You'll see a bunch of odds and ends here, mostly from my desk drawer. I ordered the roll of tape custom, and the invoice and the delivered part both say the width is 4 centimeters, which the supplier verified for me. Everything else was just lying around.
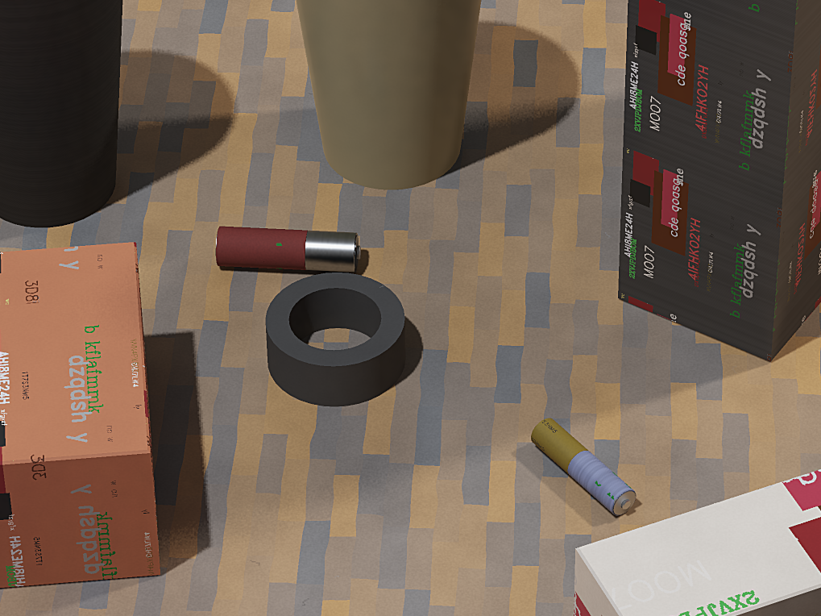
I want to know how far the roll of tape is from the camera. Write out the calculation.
Actual span = 4.0 cm (as stated)
Edges: (267, 339), (404, 339)
Apparent span = 404 − 267 = 137 px
Focal length ≈ 3660 px
Depth = focal length × actual span ÷ apparent span = 3660 × 4.0 ÷ 137 = 106.9 cm
